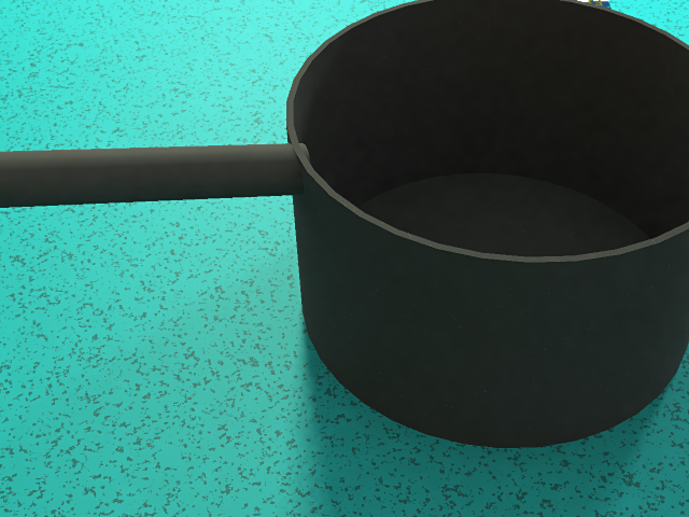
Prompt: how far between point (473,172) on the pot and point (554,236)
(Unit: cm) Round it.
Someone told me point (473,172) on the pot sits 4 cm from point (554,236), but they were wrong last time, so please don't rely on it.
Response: 7

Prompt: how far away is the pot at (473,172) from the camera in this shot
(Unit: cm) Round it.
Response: 63

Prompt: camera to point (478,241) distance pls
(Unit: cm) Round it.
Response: 59

